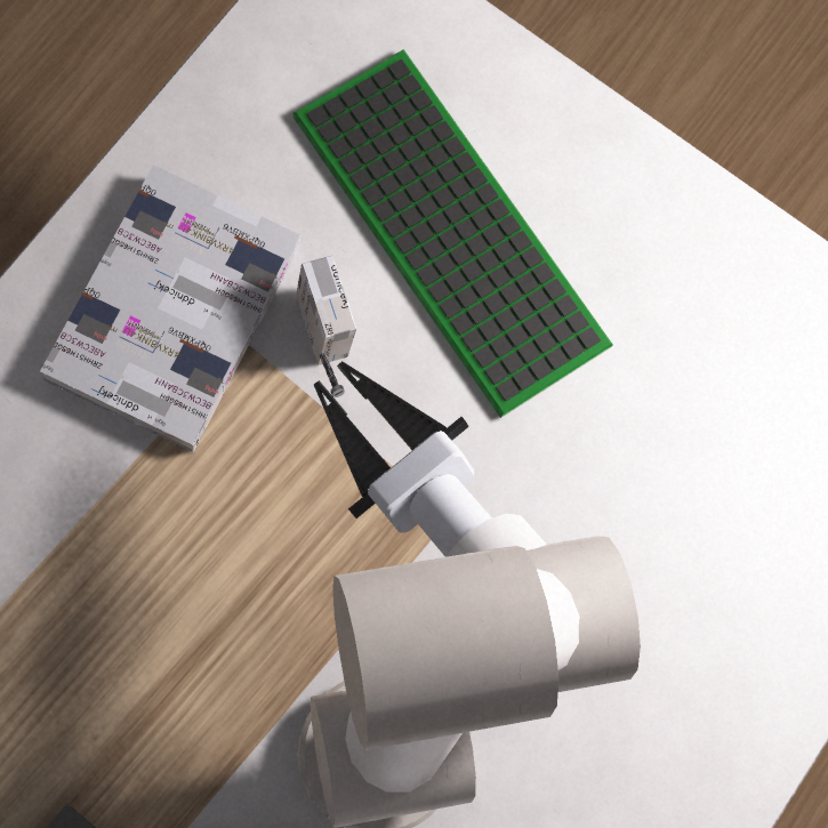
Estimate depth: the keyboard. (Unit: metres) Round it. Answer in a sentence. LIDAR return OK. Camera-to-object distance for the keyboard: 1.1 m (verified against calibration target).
The depth at the keyboard is 1.1 m.
